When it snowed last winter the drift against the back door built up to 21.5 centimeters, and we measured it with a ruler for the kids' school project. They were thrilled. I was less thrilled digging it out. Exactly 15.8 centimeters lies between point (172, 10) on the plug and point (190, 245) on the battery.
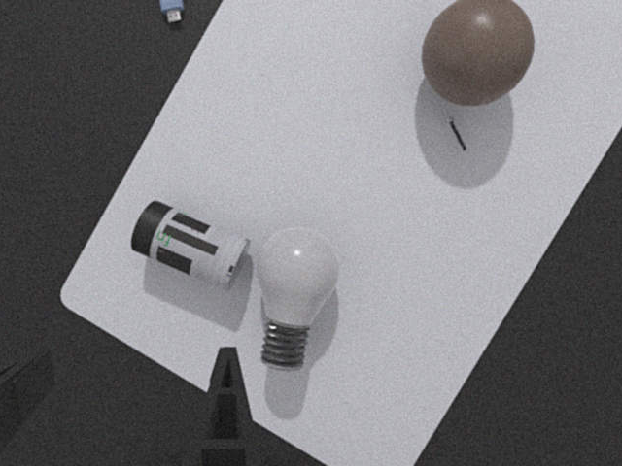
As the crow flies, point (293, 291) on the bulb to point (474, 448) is 16.7 centimeters.
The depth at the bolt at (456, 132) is 30.5 centimeters.
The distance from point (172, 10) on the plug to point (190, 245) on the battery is 15.8 centimeters.
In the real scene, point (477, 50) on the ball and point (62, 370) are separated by 32.9 centimeters, point to point.
